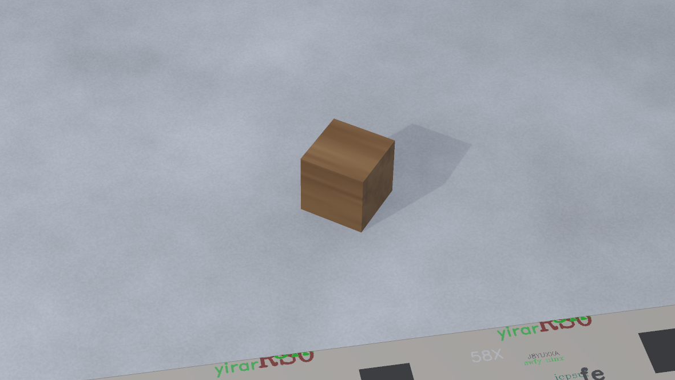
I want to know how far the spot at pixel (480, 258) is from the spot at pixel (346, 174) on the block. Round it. About 5 cm.
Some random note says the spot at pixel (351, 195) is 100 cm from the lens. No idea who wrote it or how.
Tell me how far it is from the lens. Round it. About 43 cm.
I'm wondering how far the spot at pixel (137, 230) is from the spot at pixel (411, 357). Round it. About 17 cm.
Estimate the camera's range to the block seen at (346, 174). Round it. About 42 cm.
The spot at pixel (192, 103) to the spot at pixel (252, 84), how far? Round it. About 2 cm.
